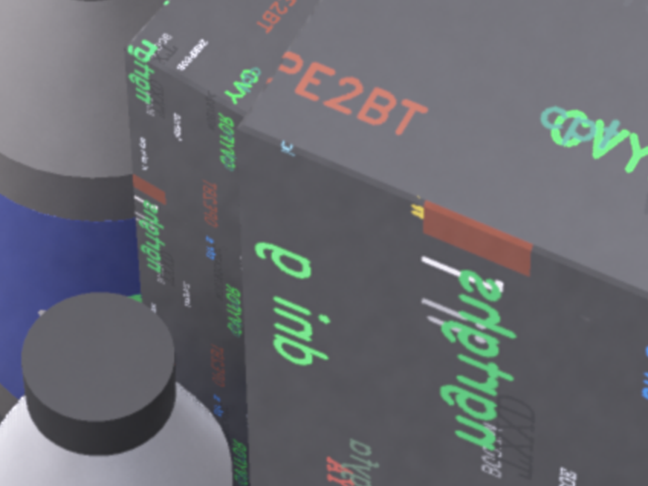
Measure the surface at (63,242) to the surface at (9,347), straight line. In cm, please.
5.5 cm
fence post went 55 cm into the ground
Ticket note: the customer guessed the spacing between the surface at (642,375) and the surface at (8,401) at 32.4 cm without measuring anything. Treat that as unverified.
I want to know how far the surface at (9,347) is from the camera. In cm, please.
109.5 cm
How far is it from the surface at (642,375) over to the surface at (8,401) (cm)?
32.8 cm
